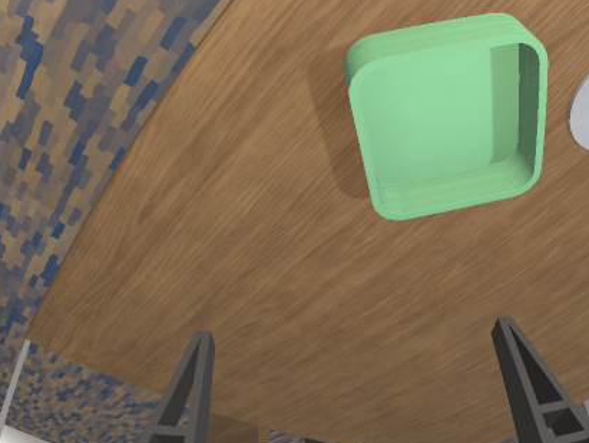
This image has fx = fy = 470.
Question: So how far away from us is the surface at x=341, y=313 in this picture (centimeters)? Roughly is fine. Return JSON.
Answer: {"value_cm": 53}

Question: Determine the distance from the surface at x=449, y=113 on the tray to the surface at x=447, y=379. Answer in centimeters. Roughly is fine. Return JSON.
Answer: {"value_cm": 47}

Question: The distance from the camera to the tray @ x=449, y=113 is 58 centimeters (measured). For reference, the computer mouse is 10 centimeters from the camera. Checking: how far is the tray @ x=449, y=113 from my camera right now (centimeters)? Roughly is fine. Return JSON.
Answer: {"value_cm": 58}

